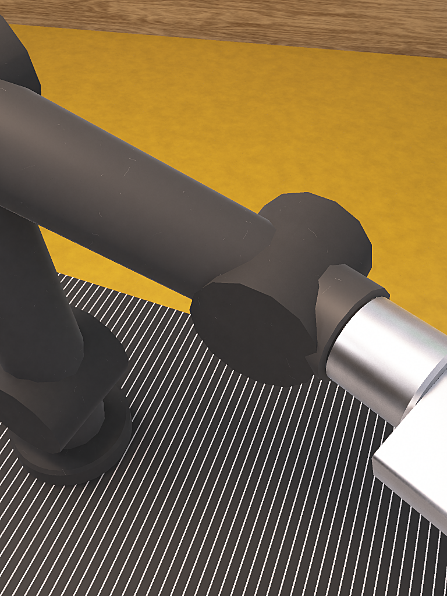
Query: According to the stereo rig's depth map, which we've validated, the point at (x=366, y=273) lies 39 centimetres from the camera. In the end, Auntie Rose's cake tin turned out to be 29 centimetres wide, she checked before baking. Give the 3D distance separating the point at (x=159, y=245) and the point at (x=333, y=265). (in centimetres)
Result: 11 centimetres.
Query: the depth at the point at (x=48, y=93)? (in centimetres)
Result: 238 centimetres.
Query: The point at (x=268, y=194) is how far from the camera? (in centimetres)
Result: 198 centimetres.
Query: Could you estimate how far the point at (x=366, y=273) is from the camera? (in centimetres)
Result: 39 centimetres.
